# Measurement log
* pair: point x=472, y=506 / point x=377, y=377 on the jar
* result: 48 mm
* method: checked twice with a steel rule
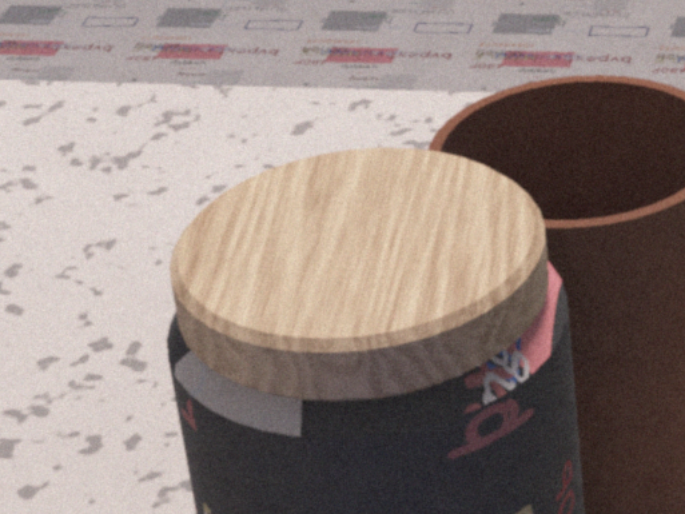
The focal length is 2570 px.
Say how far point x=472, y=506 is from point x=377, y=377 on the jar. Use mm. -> 48 mm
